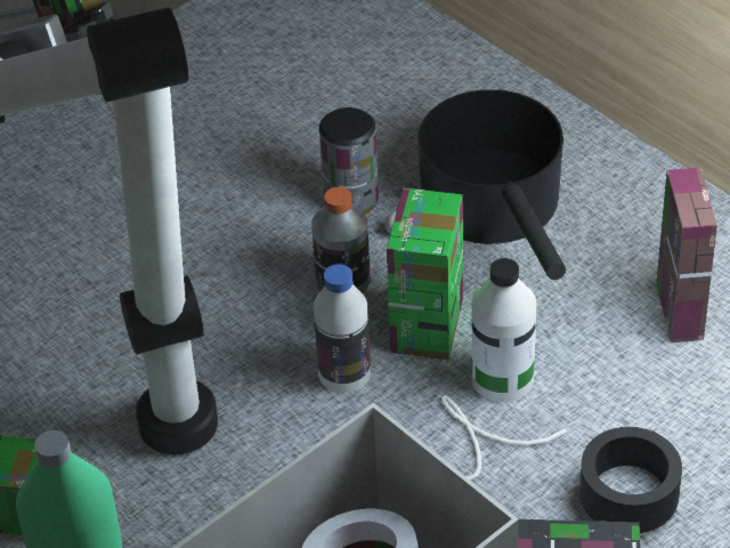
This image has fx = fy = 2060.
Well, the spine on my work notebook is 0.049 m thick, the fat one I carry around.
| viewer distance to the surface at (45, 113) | 2.62 m |
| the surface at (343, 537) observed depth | 2.02 m |
